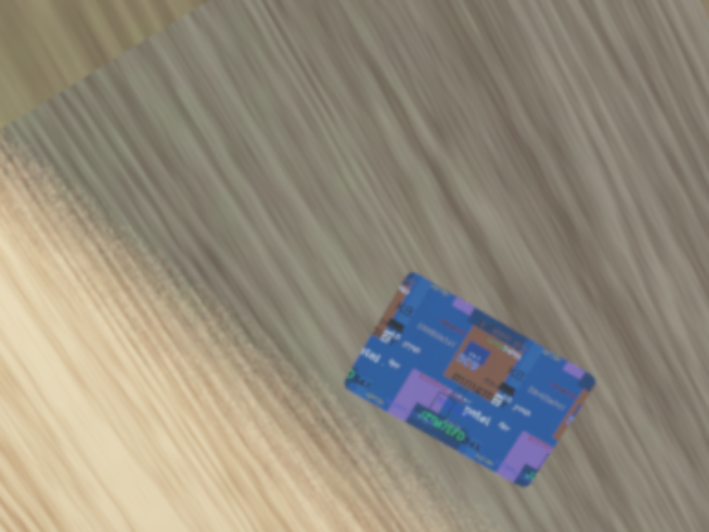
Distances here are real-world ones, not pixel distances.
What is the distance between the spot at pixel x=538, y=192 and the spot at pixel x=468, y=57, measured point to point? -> roughly 5.6cm
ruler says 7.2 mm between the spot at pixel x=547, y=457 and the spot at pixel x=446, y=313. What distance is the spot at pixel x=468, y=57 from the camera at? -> Approximately 22.7cm.
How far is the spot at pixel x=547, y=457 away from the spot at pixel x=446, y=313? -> About 7.2cm, going by the photo. Is 7.2 mm a typo?
